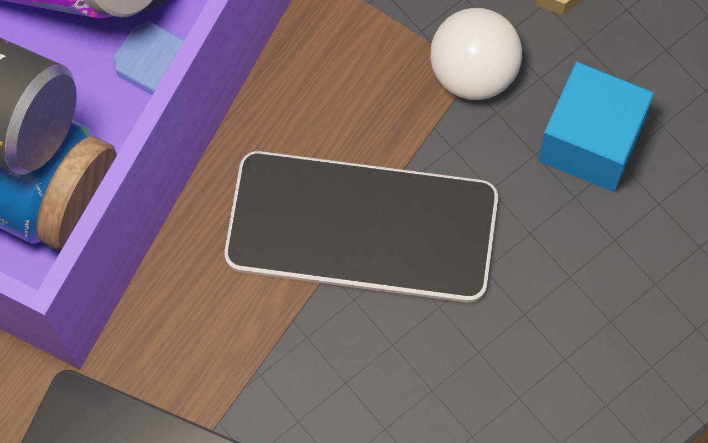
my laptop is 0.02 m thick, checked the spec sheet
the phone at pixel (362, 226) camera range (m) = 1.139
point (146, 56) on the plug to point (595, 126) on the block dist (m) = 0.284
